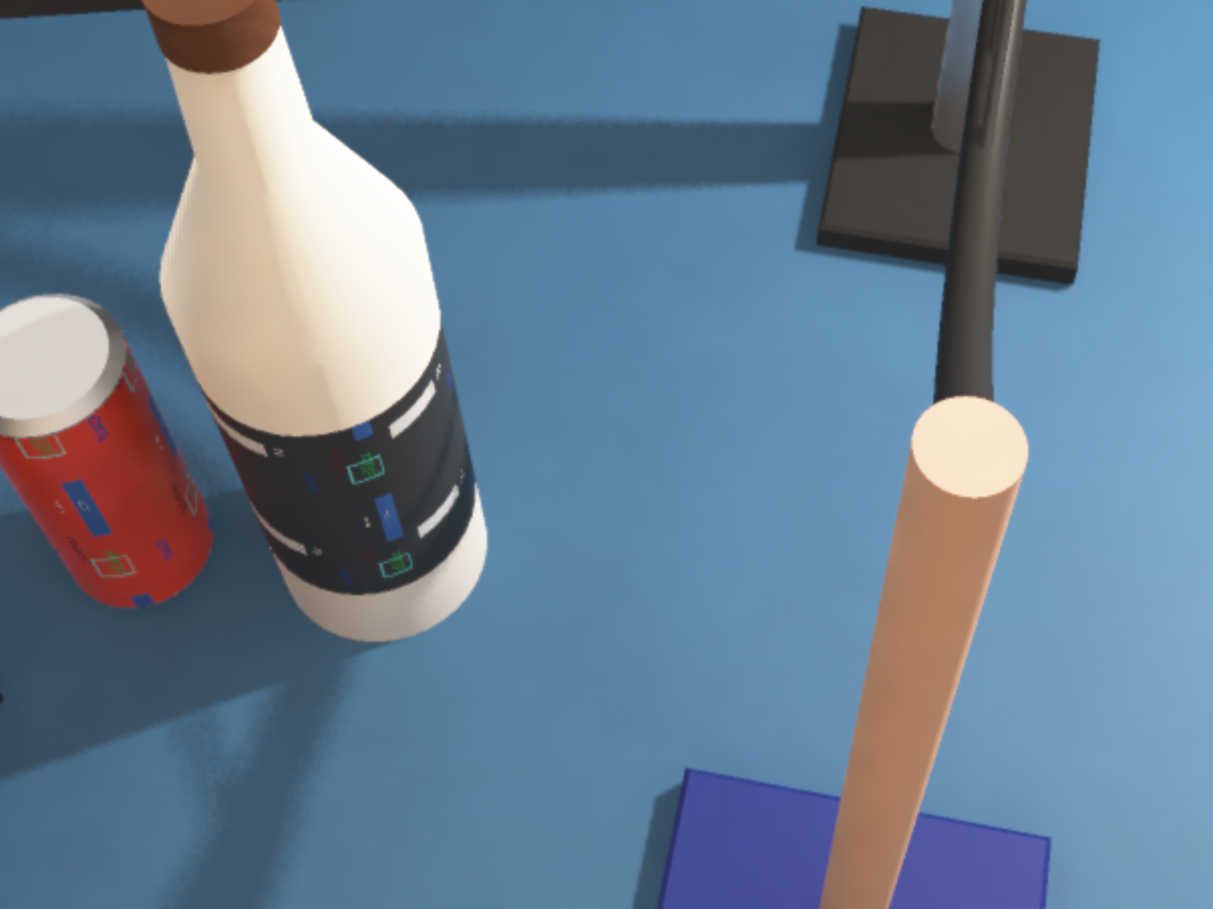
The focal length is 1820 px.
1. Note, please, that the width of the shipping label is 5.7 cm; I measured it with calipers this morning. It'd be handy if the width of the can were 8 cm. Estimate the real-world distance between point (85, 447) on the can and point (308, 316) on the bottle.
That's roughly 12.1 cm.
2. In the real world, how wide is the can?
My estimate is 5.1 cm.
